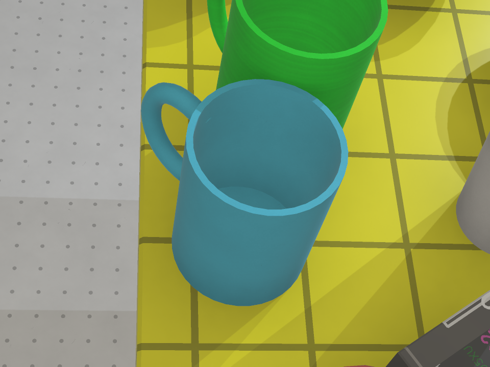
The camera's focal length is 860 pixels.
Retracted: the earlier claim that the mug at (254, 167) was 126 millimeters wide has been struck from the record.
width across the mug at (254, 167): 82 millimeters.
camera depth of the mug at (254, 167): 441 millimeters.
